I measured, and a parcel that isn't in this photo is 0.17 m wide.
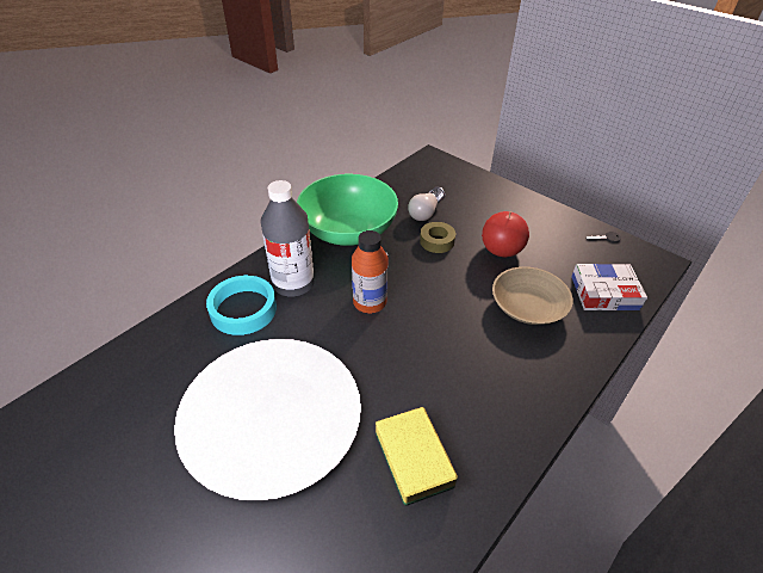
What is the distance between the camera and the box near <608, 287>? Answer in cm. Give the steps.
Physical span ≈ 9.1 cm
Edges: (576, 287), (641, 287)
Span in the image = 641 - 576 = 65 px
Focal length ≈ 530 px
Depth = focal length · physical span / span in the image = 530 · 9.1 / 65 = 74.2 cm
